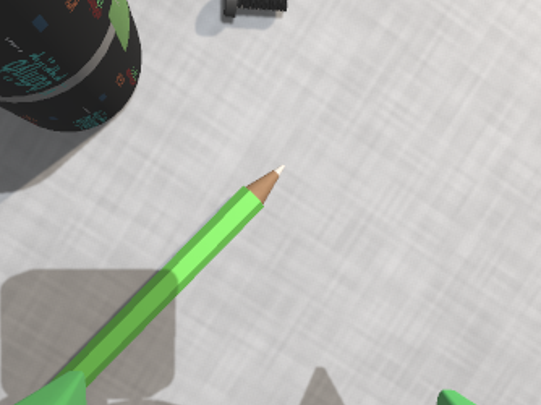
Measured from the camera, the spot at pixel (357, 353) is 219 millimetres away.
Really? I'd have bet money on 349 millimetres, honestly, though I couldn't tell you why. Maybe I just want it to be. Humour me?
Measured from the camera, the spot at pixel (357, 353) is 219 millimetres away.
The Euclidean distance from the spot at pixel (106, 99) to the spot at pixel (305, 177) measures 78 millimetres.
